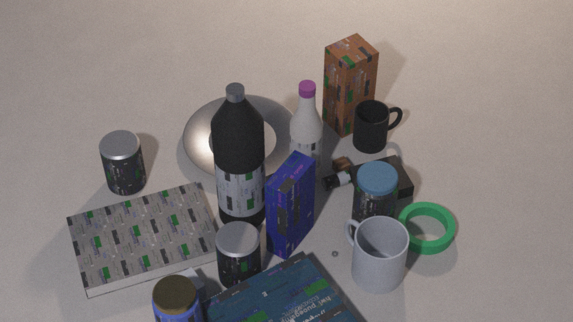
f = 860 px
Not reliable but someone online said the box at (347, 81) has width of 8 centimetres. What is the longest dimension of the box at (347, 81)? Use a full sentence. The span of the box at (347, 81) along its longest direction is 20 centimetres.
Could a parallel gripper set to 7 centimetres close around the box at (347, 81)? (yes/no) No.
